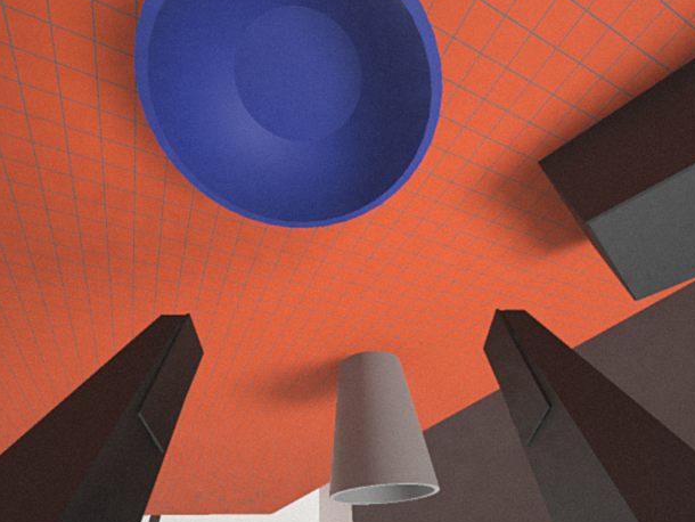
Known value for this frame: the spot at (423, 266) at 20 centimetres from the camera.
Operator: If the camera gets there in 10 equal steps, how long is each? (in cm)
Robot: 2 centimetres
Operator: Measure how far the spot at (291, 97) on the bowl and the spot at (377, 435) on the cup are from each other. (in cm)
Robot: 20.1 centimetres
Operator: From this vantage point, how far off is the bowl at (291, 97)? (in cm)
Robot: 12.2 centimetres
